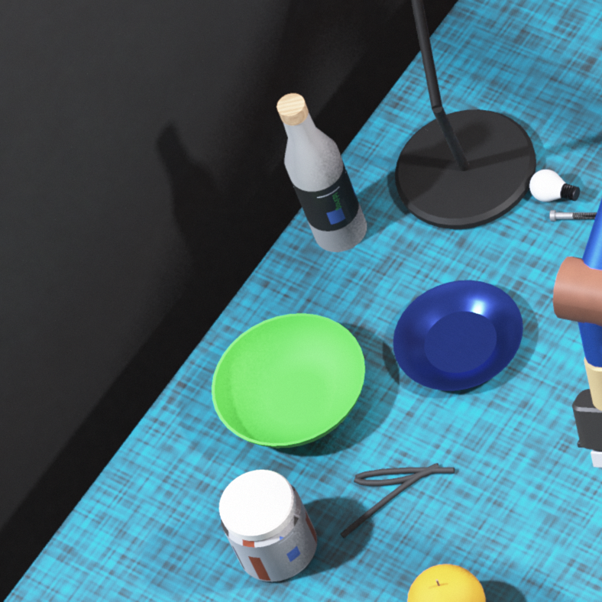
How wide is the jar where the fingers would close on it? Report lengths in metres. 0.08
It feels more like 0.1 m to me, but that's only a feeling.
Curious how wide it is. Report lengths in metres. 0.08
